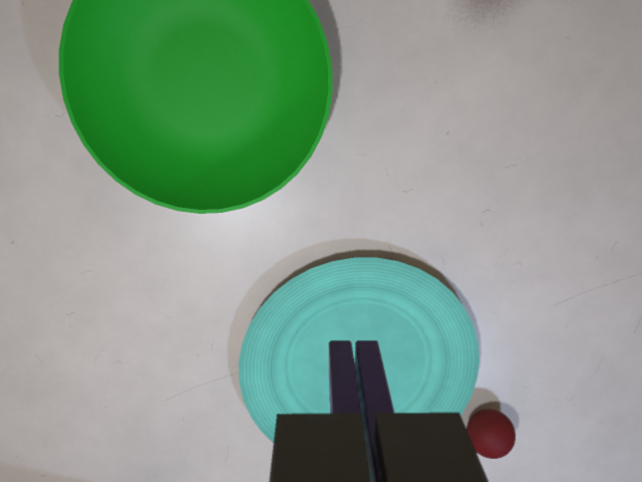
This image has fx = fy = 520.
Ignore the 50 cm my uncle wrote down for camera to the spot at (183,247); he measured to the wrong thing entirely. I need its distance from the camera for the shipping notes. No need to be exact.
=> 43 cm
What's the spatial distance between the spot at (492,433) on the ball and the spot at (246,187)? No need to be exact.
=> 30 cm
